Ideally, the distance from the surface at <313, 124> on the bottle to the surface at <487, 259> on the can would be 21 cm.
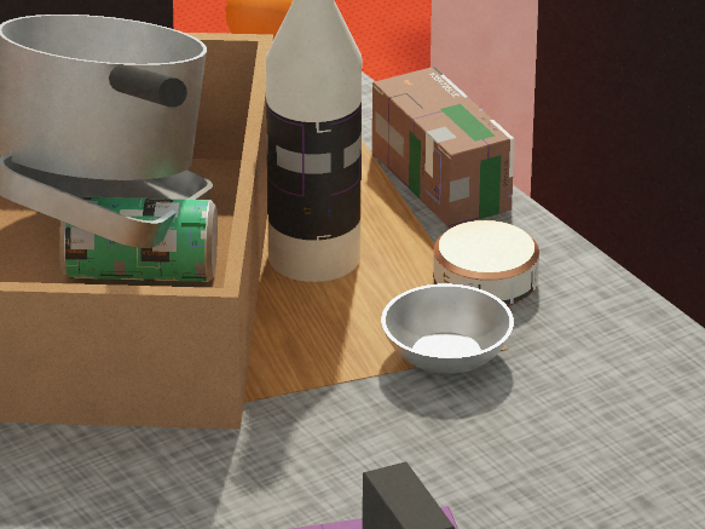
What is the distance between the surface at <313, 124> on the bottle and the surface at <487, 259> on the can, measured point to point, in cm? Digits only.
18
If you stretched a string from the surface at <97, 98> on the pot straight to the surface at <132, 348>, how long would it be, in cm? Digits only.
23
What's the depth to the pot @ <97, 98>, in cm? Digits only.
245
